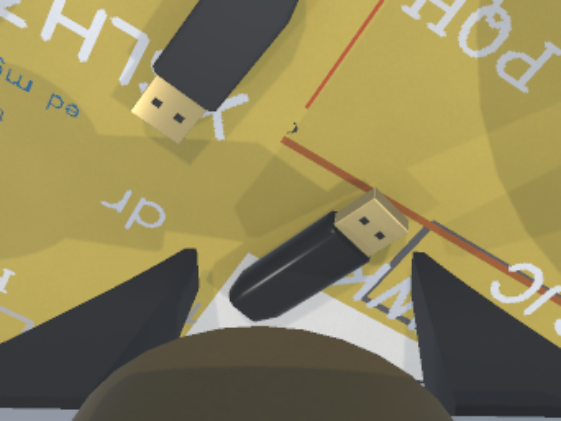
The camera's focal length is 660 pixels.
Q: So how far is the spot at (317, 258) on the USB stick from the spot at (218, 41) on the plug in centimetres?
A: ~5.3 cm
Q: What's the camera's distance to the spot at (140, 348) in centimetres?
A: I'd say 11.4 cm.
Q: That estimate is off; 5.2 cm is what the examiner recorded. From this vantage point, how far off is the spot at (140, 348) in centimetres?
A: It's 5.2 cm.
